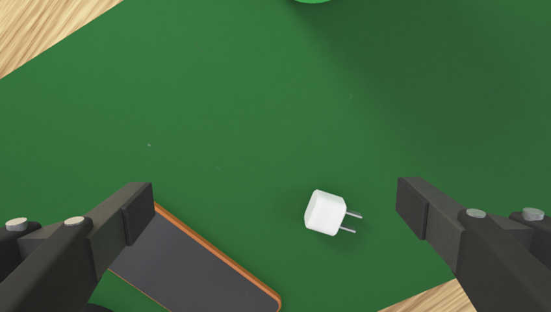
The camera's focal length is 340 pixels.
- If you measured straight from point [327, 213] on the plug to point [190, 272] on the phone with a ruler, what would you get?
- 12.4 centimeters
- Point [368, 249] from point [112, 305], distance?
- 22.5 centimeters
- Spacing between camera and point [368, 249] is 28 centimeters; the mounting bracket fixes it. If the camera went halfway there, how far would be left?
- 14 centimeters
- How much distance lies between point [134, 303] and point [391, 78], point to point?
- 27.7 centimeters
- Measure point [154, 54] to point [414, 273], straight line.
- 26.4 centimeters
